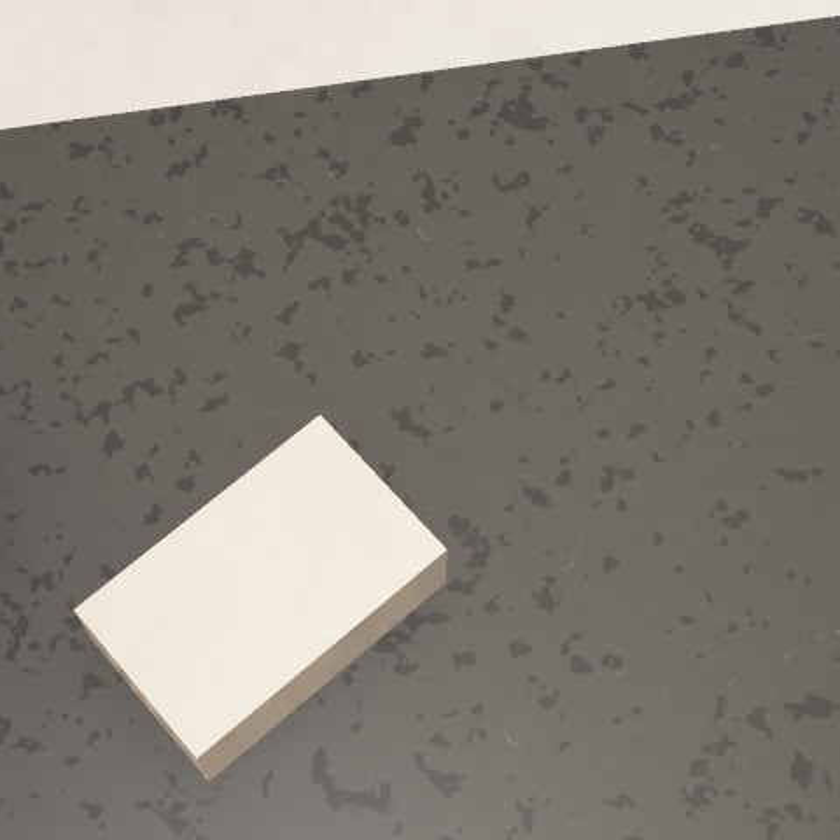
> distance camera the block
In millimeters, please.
Approximately 459 millimetres
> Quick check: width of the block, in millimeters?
Approximately 57 millimetres
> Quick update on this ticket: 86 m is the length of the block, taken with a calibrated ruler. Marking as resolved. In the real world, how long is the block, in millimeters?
86 m can't be right. It looks like about 86 millimetres.
